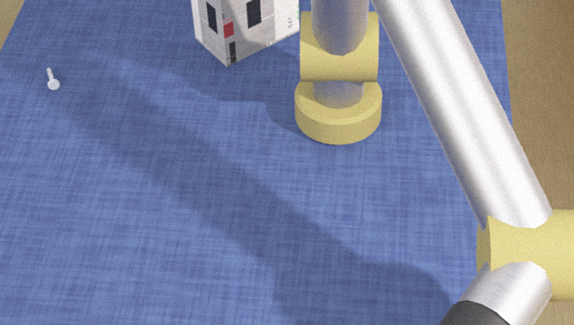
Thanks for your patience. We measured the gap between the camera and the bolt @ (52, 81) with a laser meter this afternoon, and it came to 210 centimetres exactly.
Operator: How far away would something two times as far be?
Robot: That comes to 420 centimetres.
